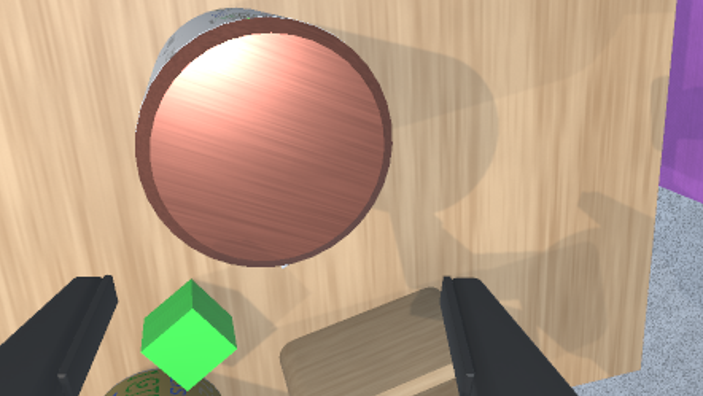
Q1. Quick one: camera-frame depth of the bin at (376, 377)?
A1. Relative to the camera, the bin at (376, 377) sits at a depth of 27 cm.

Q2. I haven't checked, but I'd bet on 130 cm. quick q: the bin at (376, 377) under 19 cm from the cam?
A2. No.

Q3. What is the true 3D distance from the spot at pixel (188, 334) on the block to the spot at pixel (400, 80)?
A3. The vector from the spot at pixel (188, 334) on the block to the spot at pixel (400, 80) has a length of 15 cm.

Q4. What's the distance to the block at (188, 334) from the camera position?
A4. Measured from the camera, the block at (188, 334) is 27 cm away.

